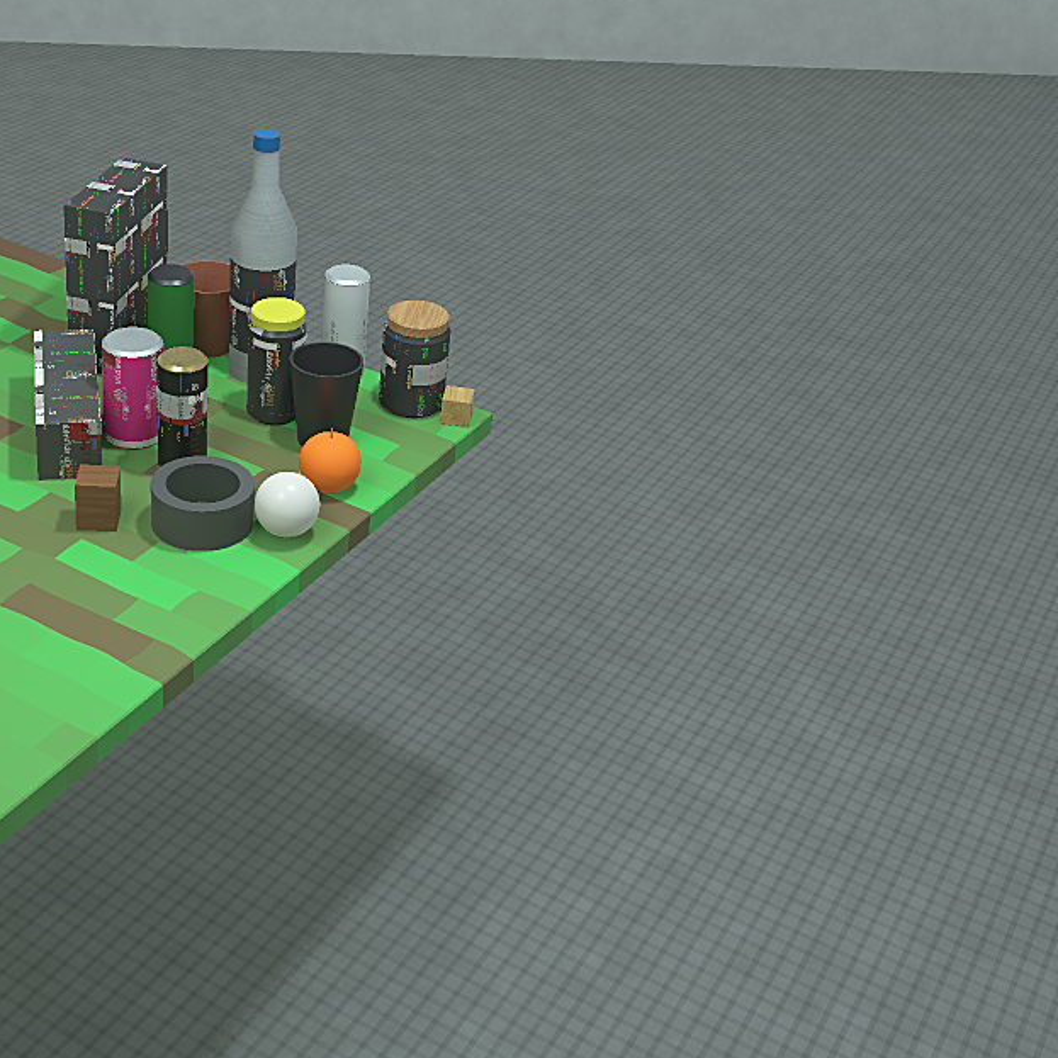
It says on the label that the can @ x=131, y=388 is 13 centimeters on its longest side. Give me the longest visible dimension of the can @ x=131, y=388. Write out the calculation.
Physical size = 13.0 cm (as stated)
Answer: 13.0 cm
